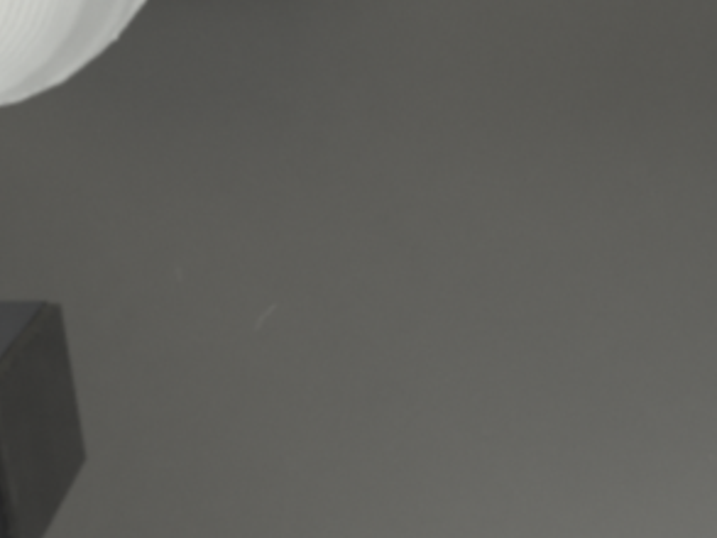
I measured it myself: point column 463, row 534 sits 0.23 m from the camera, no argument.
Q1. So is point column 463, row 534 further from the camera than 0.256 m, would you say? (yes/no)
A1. No

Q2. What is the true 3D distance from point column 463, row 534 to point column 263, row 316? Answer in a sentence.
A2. Measured point to point, point column 463, row 534 and point column 263, row 316 are 0.094 m apart.

